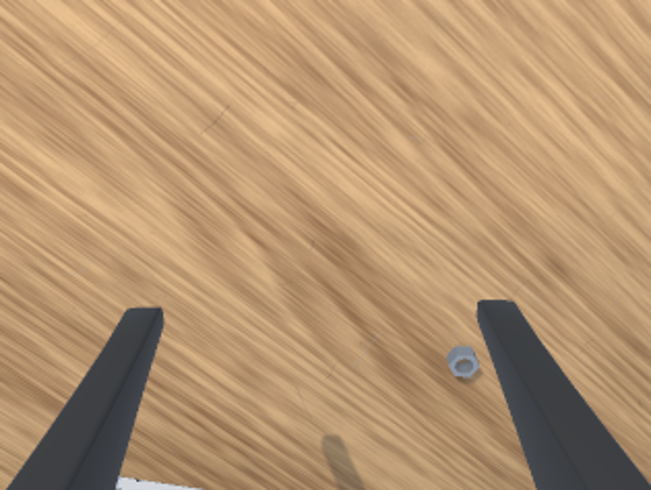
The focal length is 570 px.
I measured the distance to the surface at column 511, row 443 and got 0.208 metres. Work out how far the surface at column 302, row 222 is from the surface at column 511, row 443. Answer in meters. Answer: 0.11
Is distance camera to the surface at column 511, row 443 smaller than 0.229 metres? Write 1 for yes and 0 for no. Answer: 1
